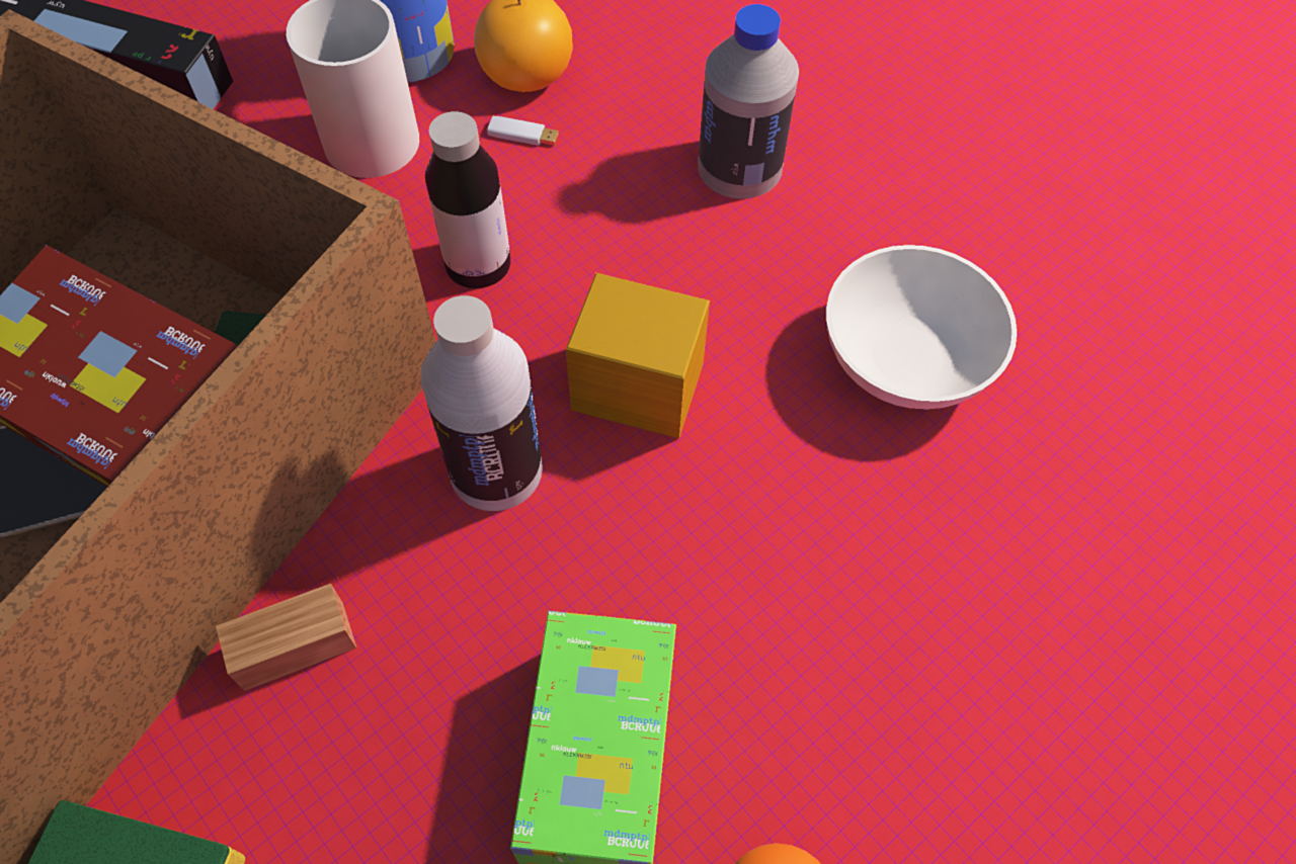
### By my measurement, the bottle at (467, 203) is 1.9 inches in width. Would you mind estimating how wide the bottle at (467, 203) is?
1.9 inches

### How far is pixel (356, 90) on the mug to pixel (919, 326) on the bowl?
It comes to 17.5 inches.

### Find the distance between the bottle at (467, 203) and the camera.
The camera is 30.1 inches from the bottle at (467, 203).

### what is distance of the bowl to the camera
Depth: 32.7 inches.

